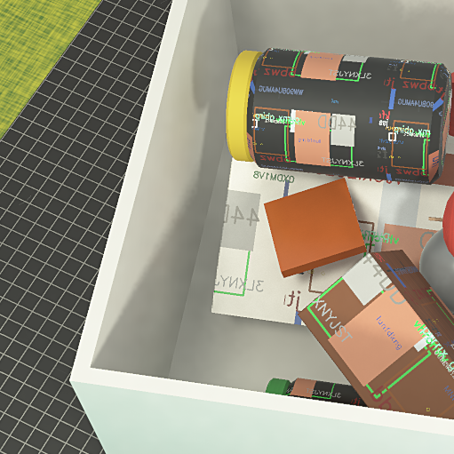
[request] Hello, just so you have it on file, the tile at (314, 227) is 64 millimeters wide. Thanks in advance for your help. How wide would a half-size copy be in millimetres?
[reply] 32 millimeters.
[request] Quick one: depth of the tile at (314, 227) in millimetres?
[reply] Approx. 1025 millimeters.
